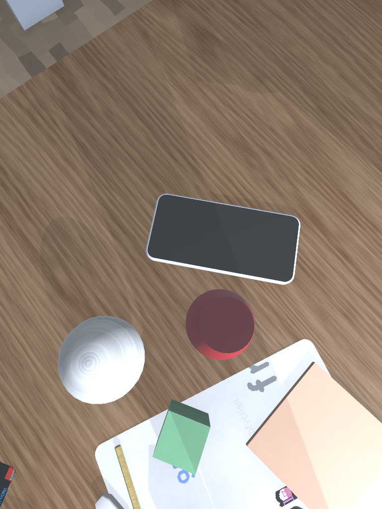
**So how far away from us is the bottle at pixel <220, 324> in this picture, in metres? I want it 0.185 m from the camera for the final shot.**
0.164 m or so.

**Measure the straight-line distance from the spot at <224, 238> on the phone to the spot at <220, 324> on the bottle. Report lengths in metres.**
It comes to 0.154 m.

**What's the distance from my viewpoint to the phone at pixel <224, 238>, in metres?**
About 0.306 m.

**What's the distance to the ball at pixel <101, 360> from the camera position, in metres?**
Approximately 0.224 m.

